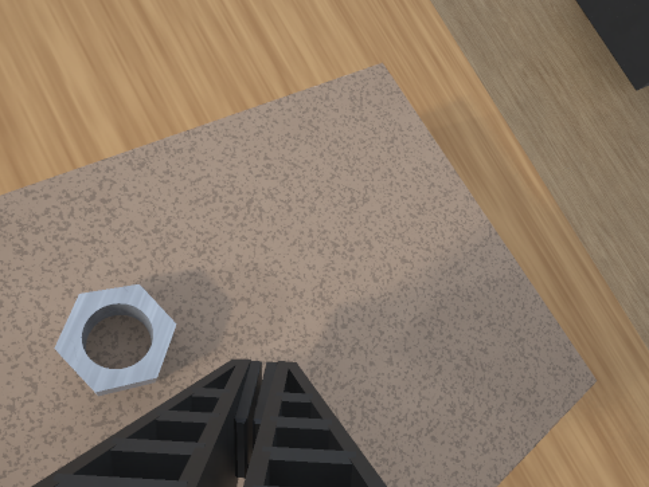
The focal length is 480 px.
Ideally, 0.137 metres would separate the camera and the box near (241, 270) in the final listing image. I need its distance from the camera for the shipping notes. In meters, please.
0.117 m
